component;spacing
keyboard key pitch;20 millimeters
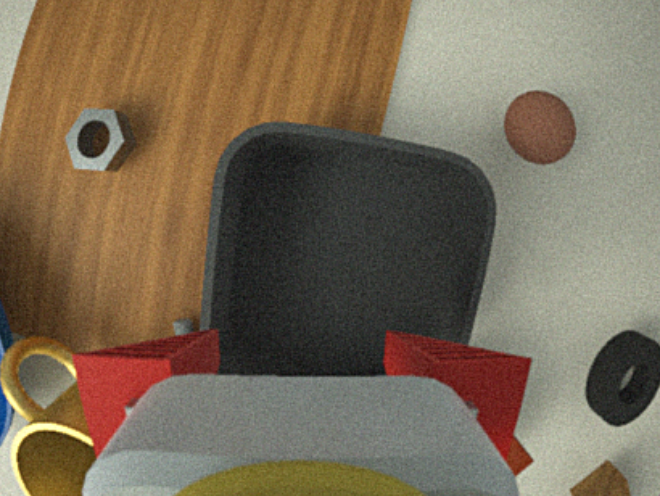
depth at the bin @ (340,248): 205 millimeters.
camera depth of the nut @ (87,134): 185 millimeters.
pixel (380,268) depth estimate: 207 millimeters.
